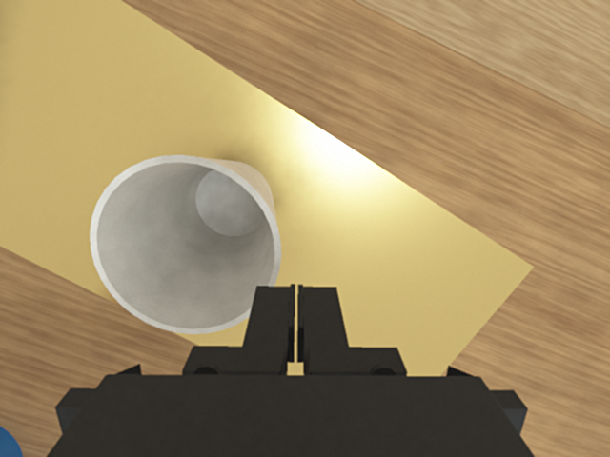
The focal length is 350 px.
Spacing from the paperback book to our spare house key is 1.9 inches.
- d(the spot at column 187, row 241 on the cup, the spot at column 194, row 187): 1.7 inches.
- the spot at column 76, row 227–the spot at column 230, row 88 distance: 6.4 inches.
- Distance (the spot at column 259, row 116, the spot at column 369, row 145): 3.3 inches.
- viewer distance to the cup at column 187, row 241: 9.3 inches.
